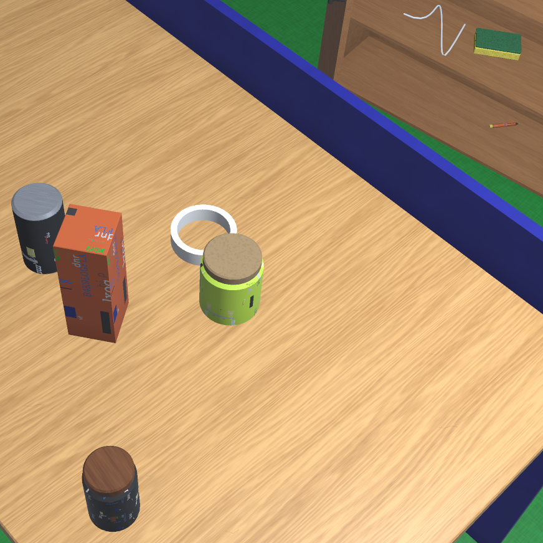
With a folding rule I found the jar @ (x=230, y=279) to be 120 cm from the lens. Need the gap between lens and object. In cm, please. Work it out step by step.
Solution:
Distance from the camera ≈ 120.0 cm (from the question)
No estimate is needed, so the answer is 120.0 cm.
